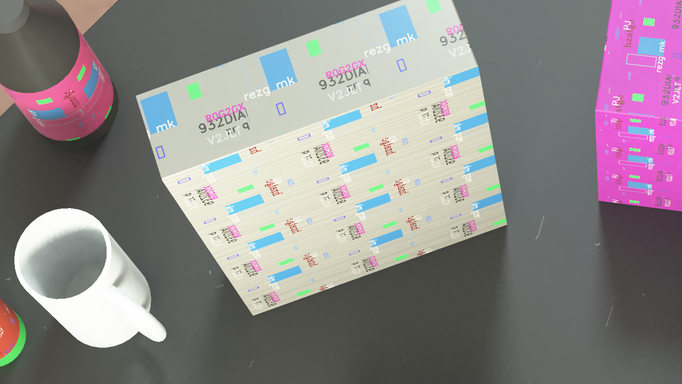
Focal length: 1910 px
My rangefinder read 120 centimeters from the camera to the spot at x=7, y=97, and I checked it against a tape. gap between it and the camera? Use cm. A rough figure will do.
120 centimeters
